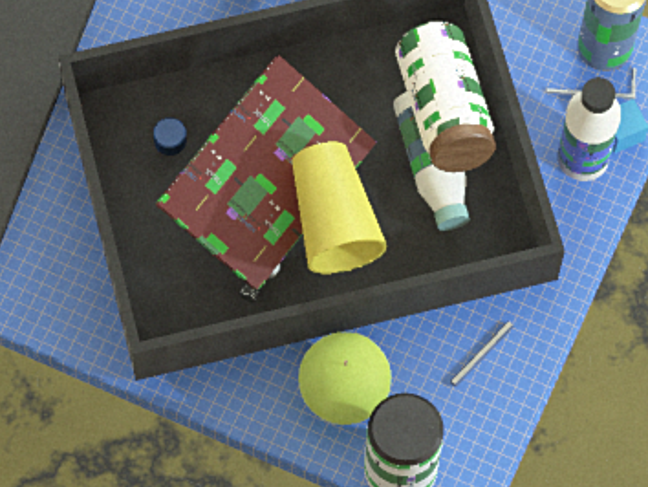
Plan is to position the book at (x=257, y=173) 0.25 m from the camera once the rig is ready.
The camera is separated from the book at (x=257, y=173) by 2.69 m.
